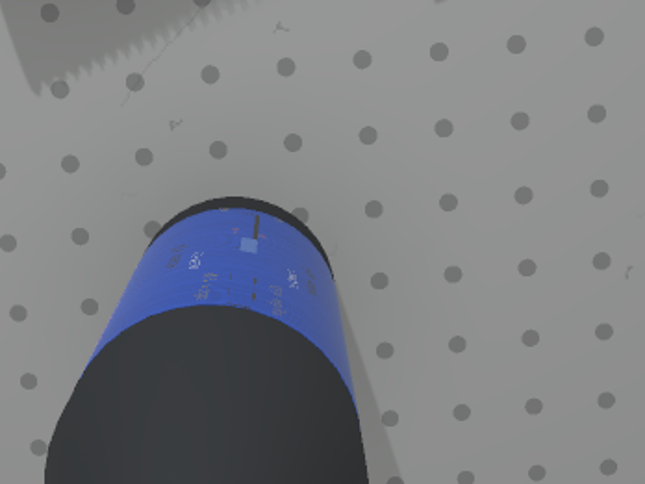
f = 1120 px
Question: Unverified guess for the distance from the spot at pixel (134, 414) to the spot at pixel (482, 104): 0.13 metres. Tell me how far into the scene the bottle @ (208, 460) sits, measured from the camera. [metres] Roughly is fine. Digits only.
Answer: 0.14

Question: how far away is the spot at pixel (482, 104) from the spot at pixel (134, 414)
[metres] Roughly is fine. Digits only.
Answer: 0.15

